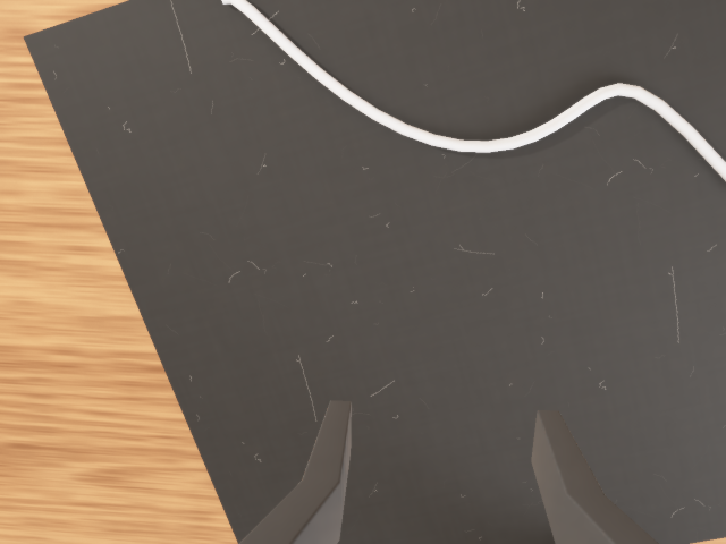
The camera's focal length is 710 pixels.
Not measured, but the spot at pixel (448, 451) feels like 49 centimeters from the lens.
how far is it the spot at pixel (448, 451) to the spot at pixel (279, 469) ~10.9 centimeters
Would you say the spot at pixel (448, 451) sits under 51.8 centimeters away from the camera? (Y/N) Y
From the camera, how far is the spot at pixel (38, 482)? ~47.6 centimeters
